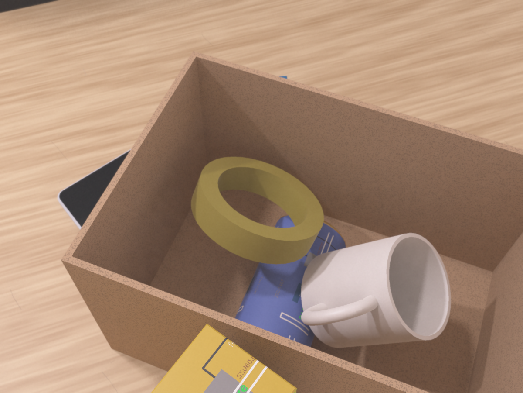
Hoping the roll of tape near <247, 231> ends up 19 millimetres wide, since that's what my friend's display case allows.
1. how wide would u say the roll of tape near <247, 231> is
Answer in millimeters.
~100 millimetres
